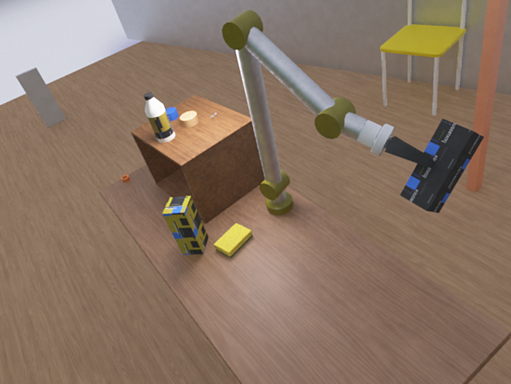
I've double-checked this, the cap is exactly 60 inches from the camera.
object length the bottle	7 inches
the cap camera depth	60 inches
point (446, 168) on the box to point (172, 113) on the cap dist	38 inches
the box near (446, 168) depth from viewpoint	36 inches
